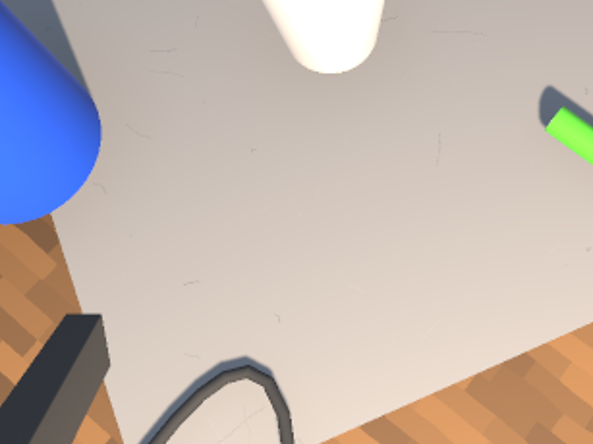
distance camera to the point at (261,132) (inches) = 14
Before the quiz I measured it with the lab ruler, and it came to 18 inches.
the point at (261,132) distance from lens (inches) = 18
